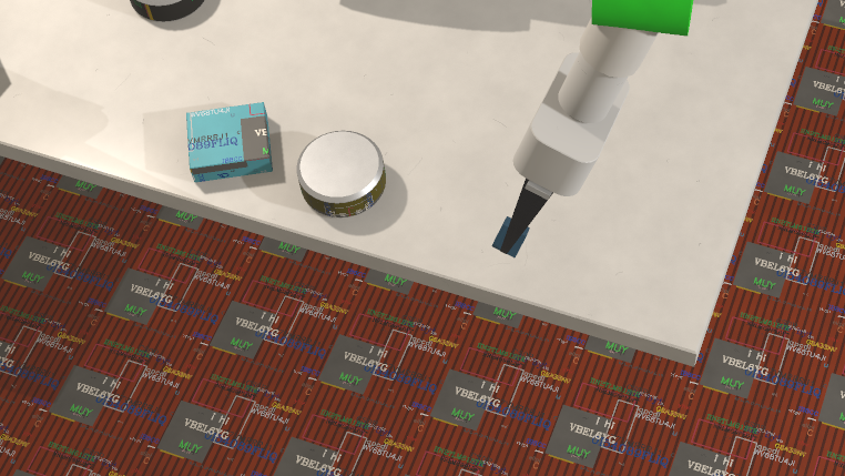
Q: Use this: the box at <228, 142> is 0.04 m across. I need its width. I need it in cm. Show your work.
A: Actual span = 4.0 cm (your figure)
No estimate is needed, so the answer is 4.0 cm.
